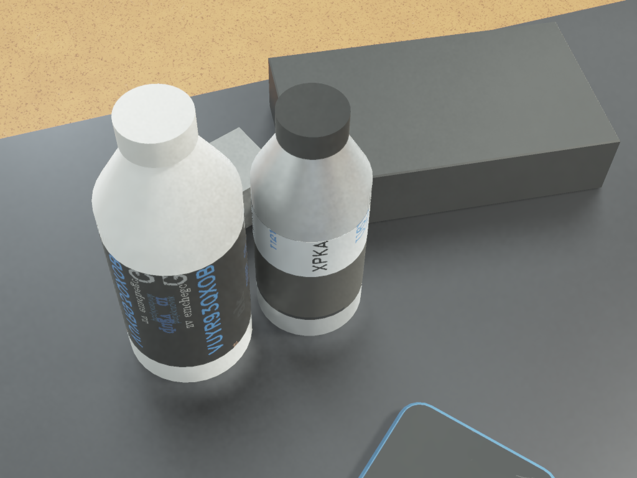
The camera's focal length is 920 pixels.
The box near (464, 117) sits 49 cm from the camera.
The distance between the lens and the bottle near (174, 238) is 35 cm.
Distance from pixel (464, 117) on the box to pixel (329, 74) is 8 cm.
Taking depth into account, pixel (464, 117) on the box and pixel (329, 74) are 8 cm apart.
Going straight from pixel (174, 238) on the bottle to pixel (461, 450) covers 17 cm.
